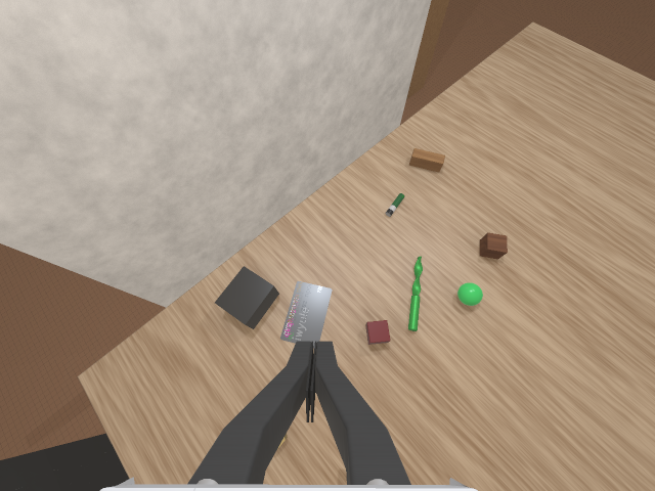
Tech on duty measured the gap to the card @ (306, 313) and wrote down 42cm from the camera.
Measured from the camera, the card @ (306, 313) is 42cm away.
